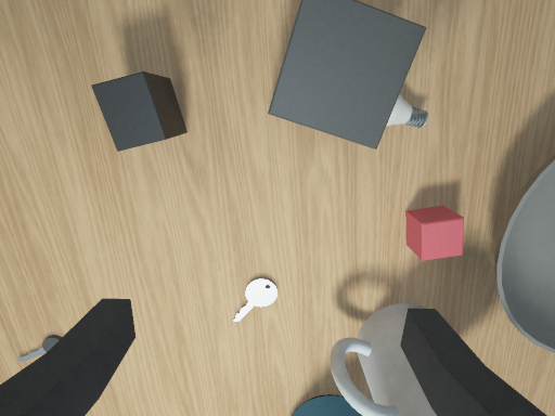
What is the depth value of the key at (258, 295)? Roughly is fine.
approximately 25 cm
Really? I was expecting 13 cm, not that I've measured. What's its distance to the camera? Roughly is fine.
approximately 25 cm
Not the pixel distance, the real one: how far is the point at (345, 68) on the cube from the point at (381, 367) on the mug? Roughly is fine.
approximately 20 cm
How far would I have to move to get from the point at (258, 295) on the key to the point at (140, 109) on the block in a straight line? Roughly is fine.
approximately 16 cm
